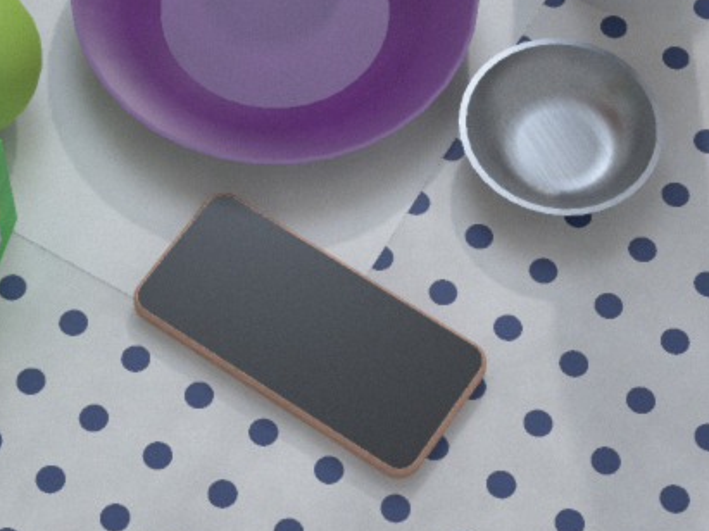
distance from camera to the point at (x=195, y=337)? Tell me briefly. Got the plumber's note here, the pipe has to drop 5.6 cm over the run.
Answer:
101.2 cm or so.
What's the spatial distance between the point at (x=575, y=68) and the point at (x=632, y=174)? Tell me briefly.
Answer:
About 6.1 cm apart.
